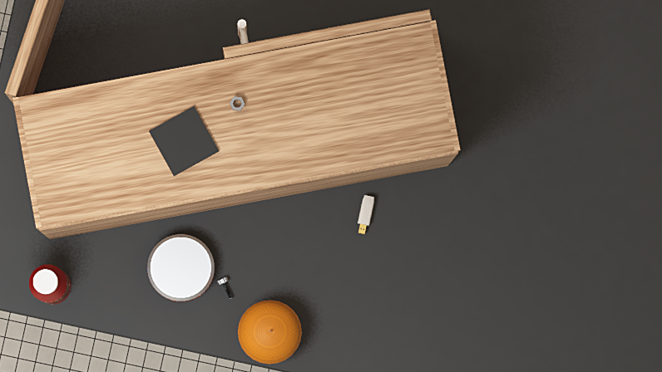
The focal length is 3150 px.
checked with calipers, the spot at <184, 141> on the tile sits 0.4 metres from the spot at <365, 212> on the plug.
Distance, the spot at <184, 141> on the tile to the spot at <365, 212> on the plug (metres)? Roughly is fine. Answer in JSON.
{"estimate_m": 0.4}

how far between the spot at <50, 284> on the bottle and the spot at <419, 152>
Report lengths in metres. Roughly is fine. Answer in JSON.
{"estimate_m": 0.6}

